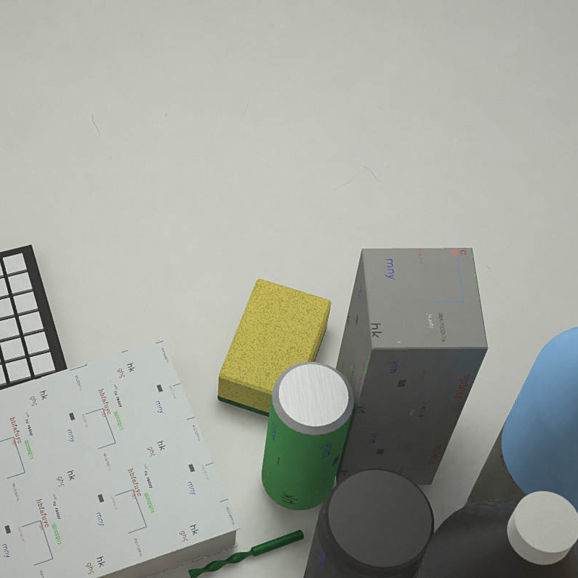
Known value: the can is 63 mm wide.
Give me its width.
No need to estimate: it's 63 mm.
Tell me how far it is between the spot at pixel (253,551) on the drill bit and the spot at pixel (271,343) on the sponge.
It comes to 191 mm.
